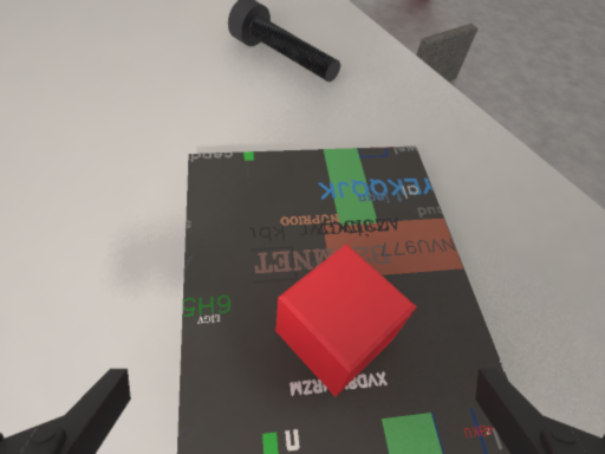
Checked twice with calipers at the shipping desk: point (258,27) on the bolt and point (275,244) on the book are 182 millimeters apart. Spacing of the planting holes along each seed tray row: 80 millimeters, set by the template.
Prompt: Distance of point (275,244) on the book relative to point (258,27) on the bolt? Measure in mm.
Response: 182 millimeters

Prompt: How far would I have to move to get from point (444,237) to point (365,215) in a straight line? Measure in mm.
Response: Approximately 41 millimeters

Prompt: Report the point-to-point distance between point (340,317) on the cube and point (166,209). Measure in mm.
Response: Approximately 126 millimeters

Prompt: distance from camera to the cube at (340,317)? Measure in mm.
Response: Approximately 145 millimeters

